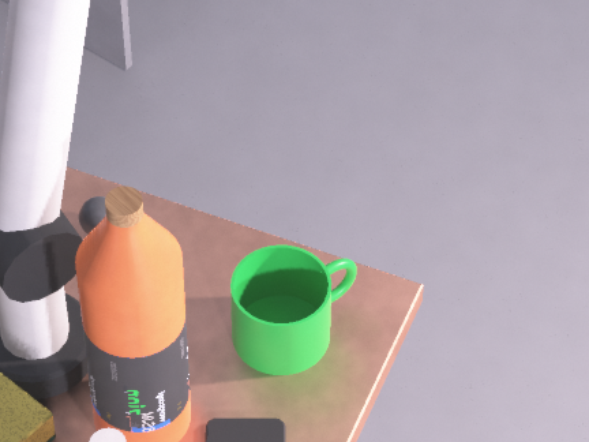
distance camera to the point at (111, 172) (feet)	10.6
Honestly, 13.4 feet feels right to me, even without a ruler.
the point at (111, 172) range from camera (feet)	10.6
